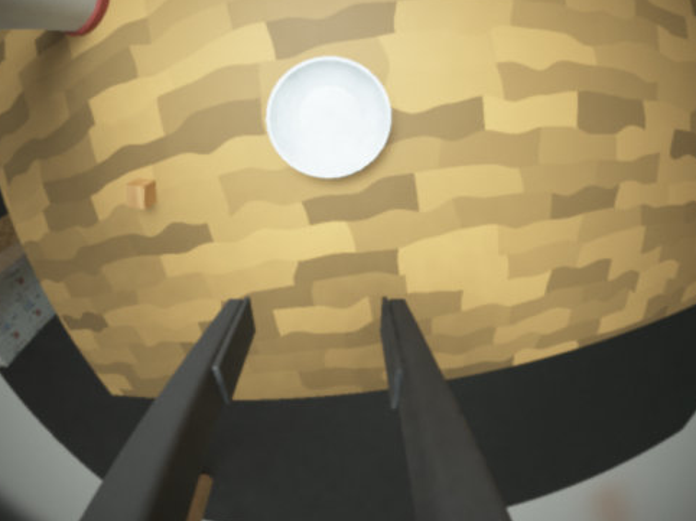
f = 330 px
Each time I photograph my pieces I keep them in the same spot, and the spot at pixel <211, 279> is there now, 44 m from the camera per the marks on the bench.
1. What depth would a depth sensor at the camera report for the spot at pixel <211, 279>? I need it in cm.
That 44 m doesn't fit this picture. I'd estimate 44.4cm.
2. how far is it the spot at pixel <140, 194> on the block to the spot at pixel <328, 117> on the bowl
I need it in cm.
25cm
